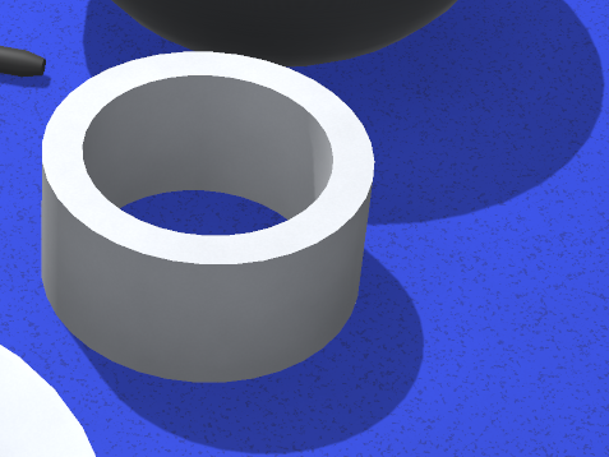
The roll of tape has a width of 9.7 cm.
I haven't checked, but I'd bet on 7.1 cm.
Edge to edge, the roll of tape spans 9.7 cm.
